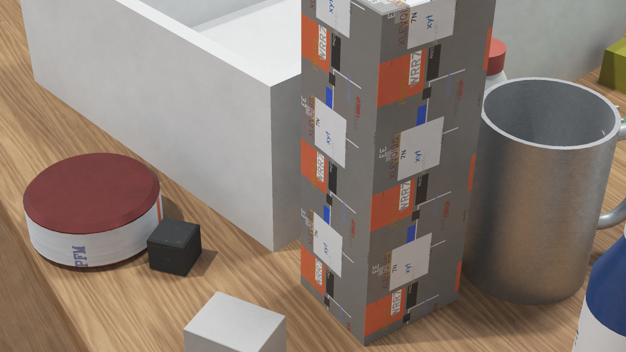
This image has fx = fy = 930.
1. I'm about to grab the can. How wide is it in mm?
around 82 mm
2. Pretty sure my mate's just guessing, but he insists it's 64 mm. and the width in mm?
around 82 mm
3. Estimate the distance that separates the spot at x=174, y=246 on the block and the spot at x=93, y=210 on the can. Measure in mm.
around 56 mm
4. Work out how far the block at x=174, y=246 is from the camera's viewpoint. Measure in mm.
around 557 mm
